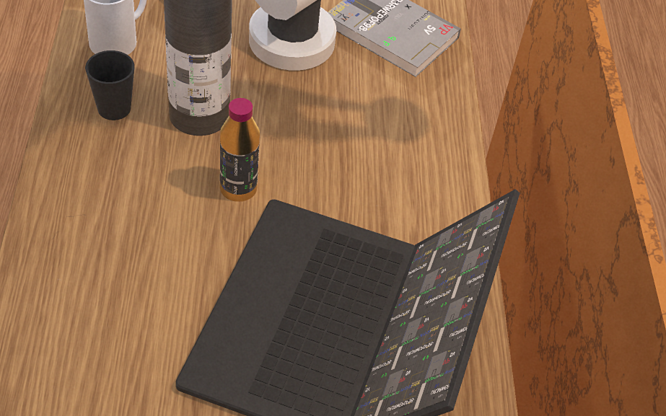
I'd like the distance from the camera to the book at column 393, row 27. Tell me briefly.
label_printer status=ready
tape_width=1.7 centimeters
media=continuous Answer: Approximately 163.7 centimeters.
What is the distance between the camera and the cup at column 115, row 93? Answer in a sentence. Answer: The camera is 143.8 centimeters from the cup at column 115, row 93.
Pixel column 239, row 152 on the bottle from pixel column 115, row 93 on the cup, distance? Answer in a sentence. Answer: My estimate is 22.5 centimeters.
